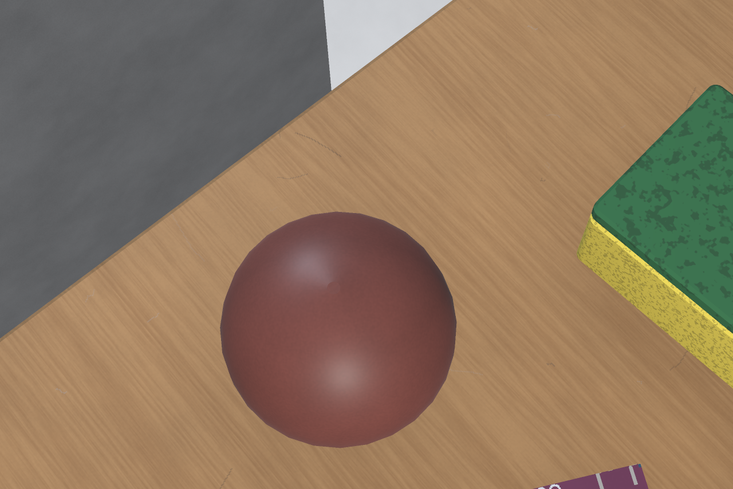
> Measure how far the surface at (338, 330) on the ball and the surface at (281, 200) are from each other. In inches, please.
Roughly 3.8 inches.
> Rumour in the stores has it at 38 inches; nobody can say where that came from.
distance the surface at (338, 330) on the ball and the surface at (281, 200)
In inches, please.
I'd say 3.8 inches.
